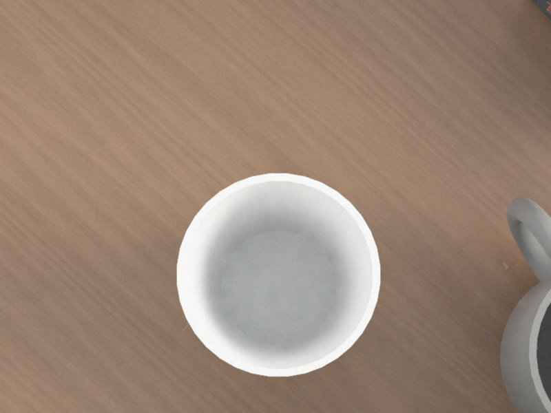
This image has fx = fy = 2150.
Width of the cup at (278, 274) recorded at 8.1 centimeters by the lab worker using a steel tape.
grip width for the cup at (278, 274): 8.1 centimeters
